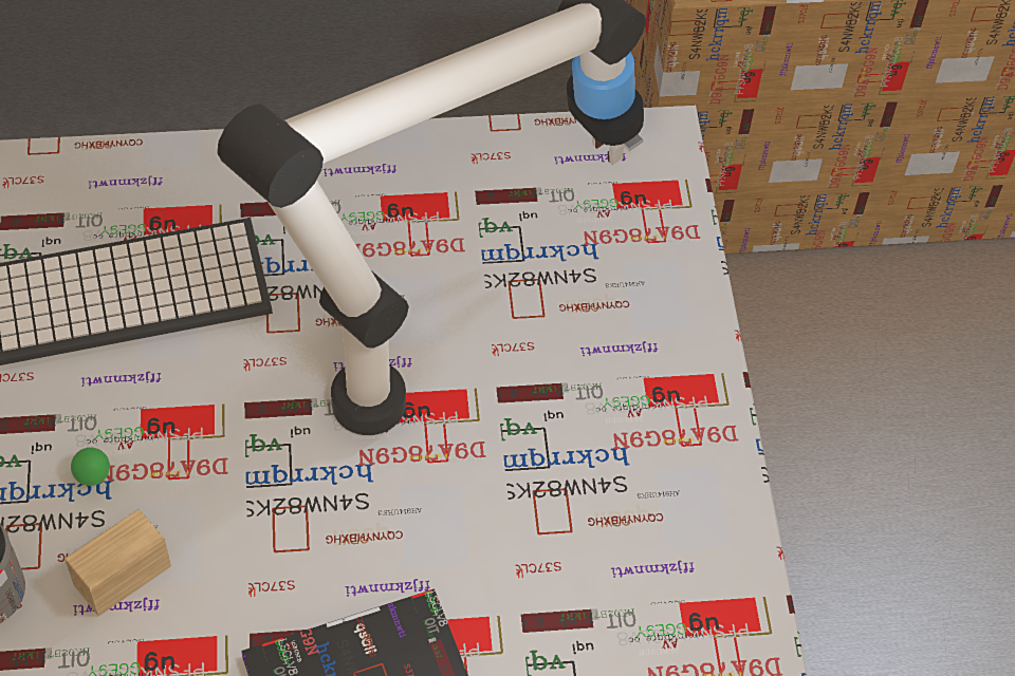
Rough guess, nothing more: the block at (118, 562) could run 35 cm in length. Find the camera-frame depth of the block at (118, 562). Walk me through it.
Real size ≈ 9.7 cm
Edges: (77, 590), (160, 534)
Size in the image = √((160 - 77)² + (590 - 534)²) = 100 px
Focal length ≈ 1900 px
Depth = focal length × real size / size in the image = 1900 × 9.7 / 100 = 184.3 cm
